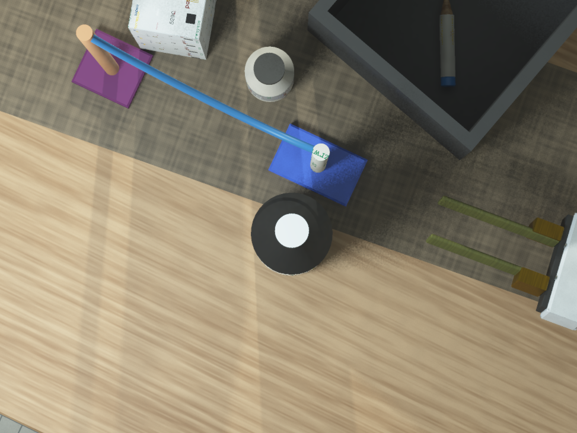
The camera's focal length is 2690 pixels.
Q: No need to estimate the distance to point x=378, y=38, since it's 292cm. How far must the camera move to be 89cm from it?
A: 203cm
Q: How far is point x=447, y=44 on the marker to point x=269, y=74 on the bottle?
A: 22cm
